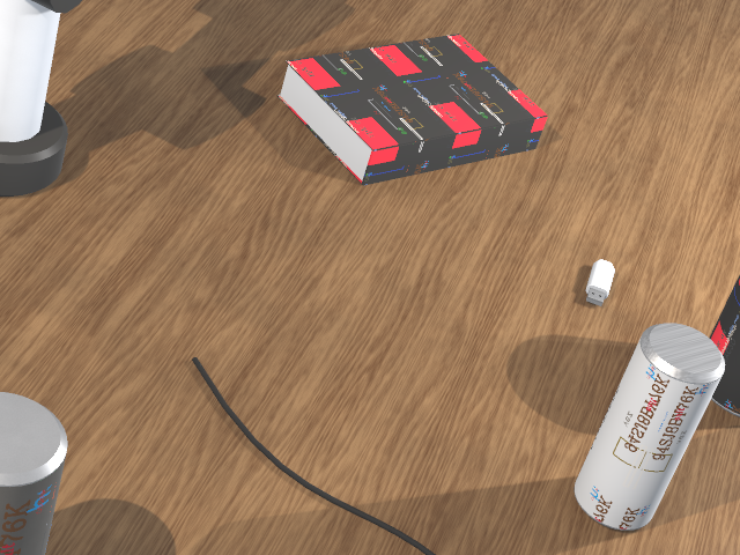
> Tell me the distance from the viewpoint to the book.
approximately 142.4 centimetres
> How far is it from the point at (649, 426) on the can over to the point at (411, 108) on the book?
approximately 41.2 centimetres
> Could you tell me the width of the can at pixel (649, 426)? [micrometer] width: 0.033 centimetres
About 5.2 centimetres, going by the photo. Is 0.033 centimetres a typo?
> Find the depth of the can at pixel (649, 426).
approximately 110.3 centimetres
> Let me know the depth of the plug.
approximately 134.7 centimetres
